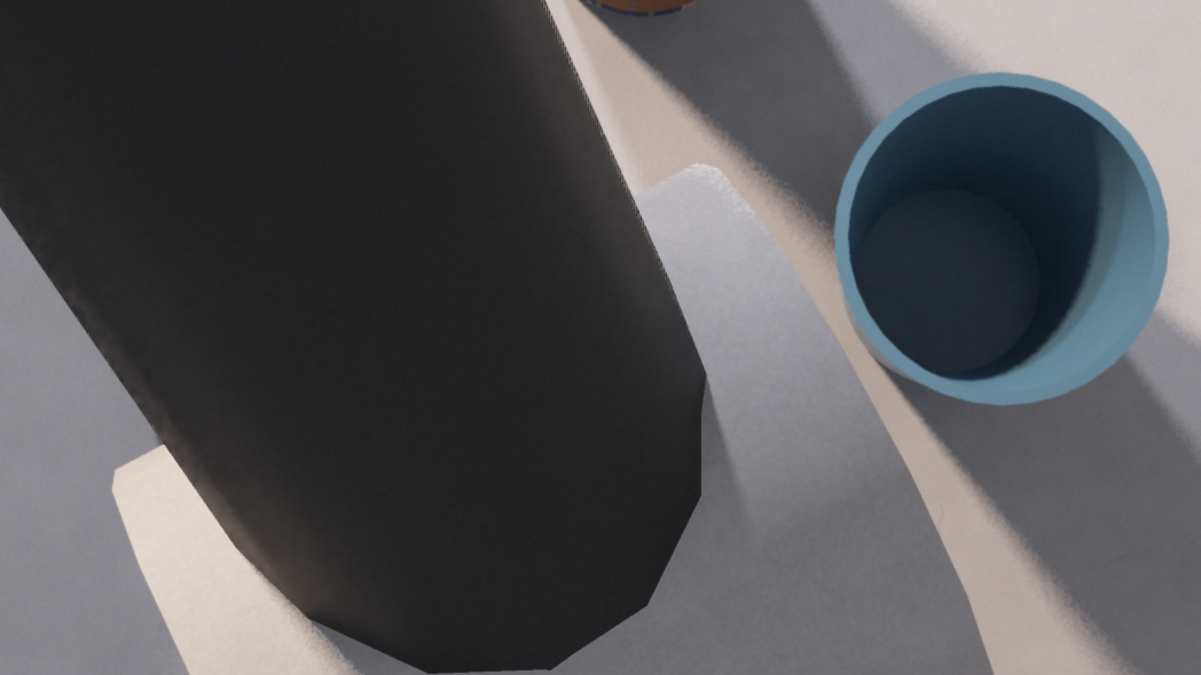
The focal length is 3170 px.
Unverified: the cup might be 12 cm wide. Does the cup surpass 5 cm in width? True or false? true
